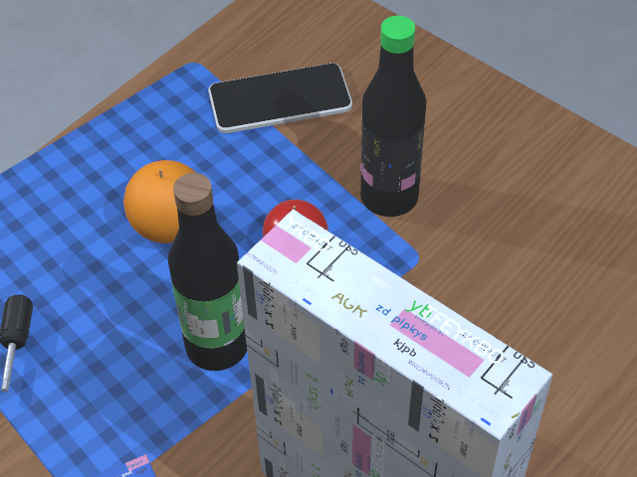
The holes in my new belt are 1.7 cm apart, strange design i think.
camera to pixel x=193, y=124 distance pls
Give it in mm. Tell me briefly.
Roughly 1289 millimetres from the viewpoint.

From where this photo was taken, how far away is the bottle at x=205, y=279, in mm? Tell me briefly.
989 millimetres.

